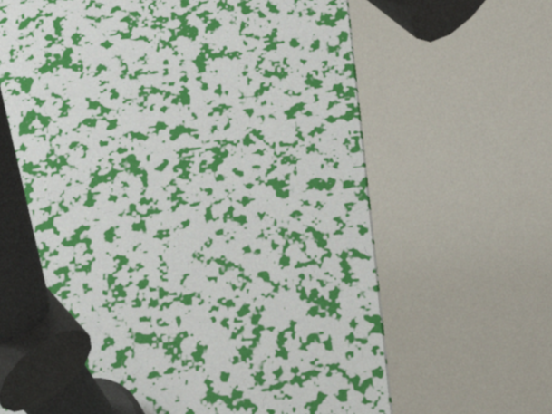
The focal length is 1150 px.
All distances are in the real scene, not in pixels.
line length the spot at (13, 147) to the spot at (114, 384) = 0.315 meters
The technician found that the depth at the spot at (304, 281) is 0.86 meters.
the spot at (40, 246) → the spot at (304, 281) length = 0.211 meters
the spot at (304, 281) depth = 0.86 meters
